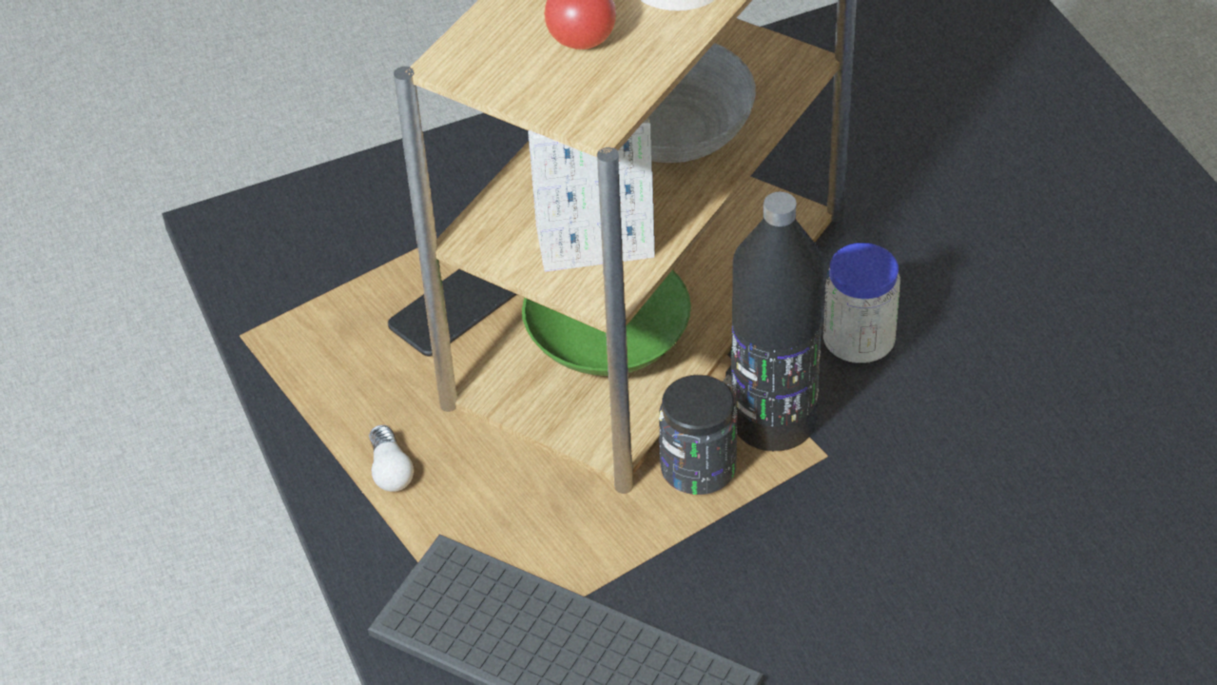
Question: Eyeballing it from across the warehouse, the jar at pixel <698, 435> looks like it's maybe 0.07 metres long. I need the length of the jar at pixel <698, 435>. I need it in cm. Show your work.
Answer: Distance ≈ 222.7 cm
Edge pixels: (697, 375), (697, 494)
Span in pixels = 494 - 375 = 119 px
Focal length ≈ 2230 px
True span = distance * span in pixels / focal length = 222.7 * 119 / 2230 = 11.9 cm
